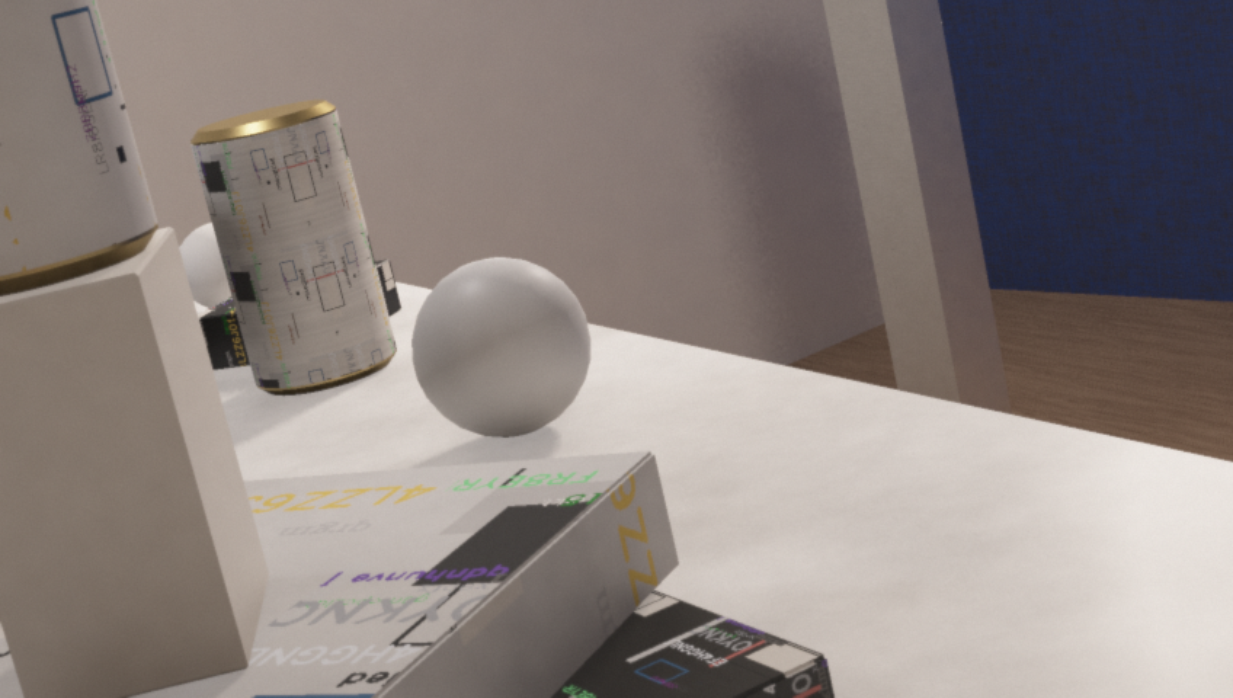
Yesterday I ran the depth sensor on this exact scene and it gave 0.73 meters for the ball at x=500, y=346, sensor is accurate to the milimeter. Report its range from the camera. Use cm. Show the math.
Distance from the camera ≈ 73.0 cm (from the question)
Answer: 73.0 cm
